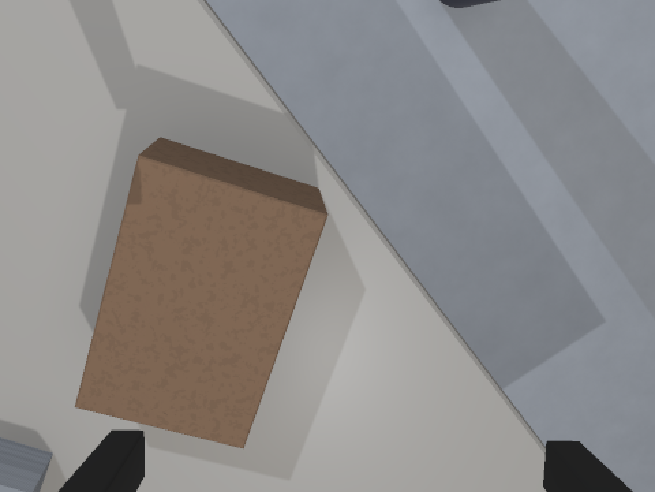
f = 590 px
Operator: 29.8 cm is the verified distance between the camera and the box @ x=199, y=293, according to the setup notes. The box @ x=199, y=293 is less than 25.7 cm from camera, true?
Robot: No
